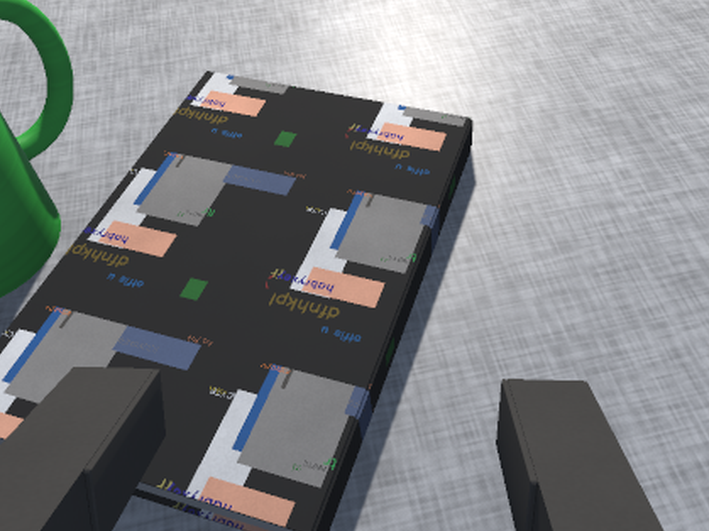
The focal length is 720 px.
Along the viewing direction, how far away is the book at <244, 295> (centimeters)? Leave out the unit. 24.6
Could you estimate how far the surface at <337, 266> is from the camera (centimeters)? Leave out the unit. 25.1
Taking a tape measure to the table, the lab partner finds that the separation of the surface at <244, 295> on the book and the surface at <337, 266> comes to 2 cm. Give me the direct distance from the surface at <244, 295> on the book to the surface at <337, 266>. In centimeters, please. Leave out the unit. 2
